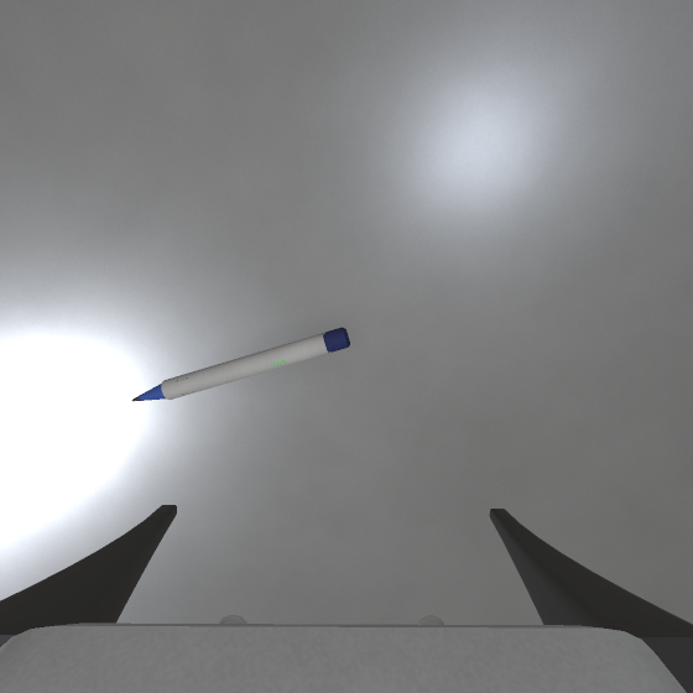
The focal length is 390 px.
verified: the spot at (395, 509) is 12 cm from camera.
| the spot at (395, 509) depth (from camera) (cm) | 12 |
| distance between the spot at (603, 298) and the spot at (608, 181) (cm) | 3 |
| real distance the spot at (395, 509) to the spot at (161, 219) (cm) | 11 |
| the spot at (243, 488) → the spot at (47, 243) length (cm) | 9 |
